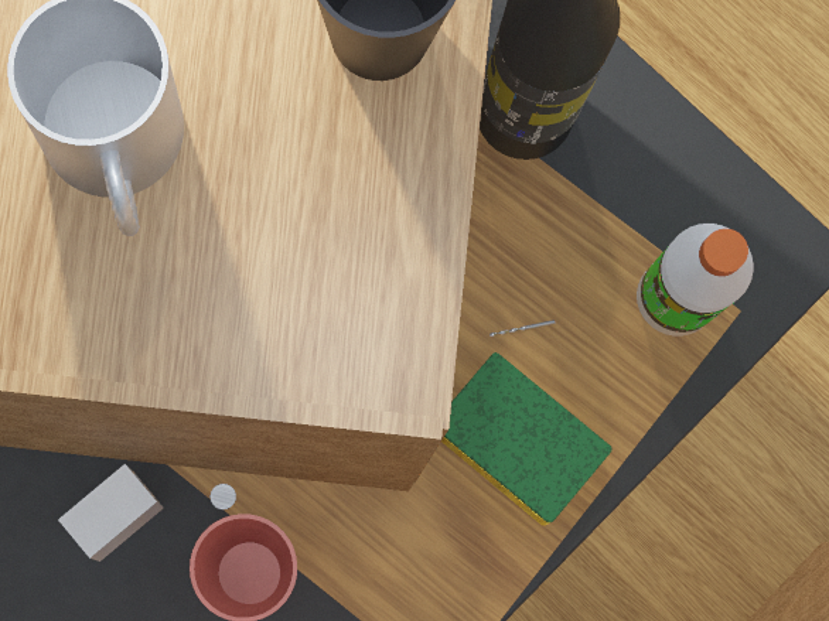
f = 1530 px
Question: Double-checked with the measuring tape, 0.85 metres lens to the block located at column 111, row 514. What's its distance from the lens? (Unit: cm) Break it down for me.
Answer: Distance = 85.0 cm, as given
So the depth is 85.0 cm.
